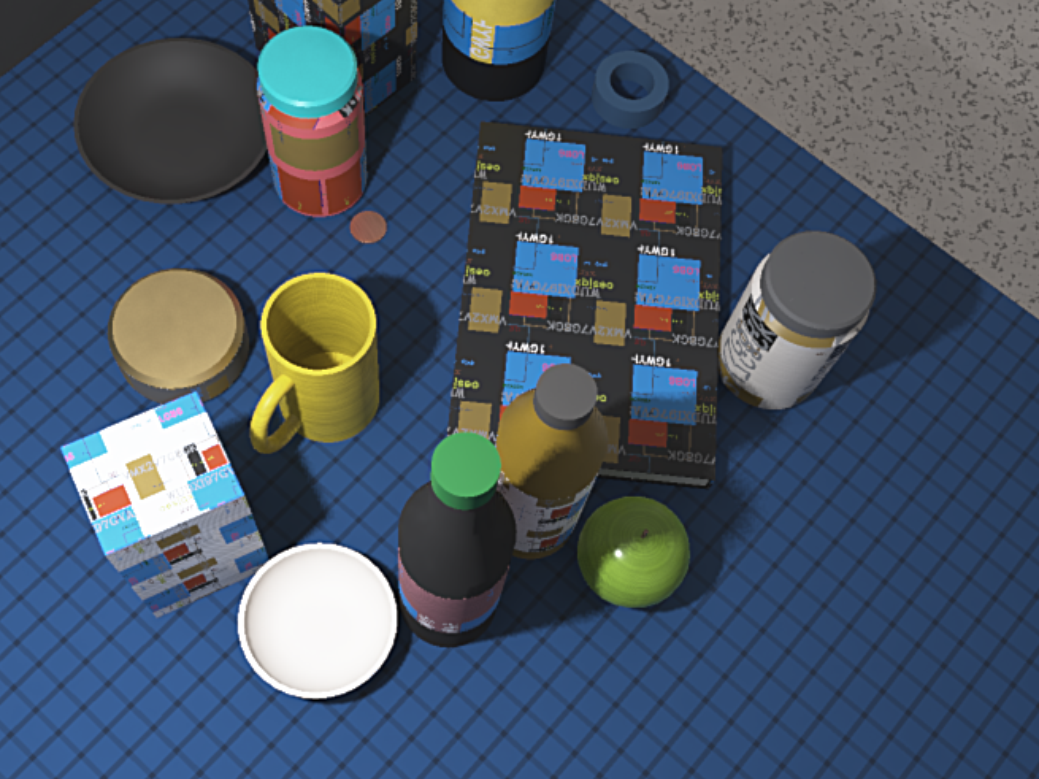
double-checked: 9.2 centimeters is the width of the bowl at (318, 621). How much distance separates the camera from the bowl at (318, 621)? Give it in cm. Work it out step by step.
Physical size = 9.2 cm (from the question)
Opposite edges: (238, 621), (395, 621)
Size in pixels = 395 - 238 = 157 px
Focal length ≈ 1190 px
Depth = focal length · physical size / size in pixels = 1190 · 9.2 / 157 = 69.7 cm
